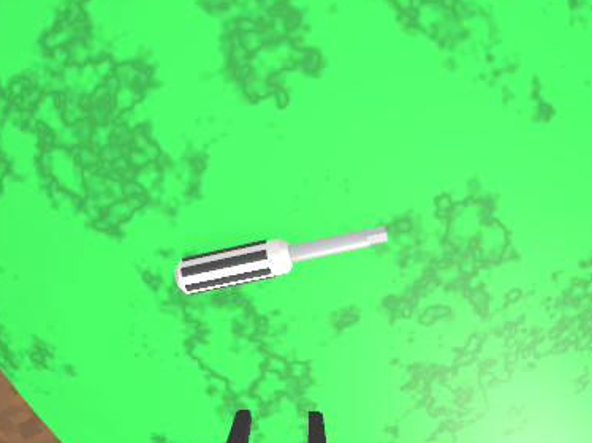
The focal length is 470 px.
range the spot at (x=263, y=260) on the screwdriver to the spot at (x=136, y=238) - 0.073 m
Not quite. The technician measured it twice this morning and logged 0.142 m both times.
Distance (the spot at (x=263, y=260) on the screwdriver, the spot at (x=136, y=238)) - 0.142 m
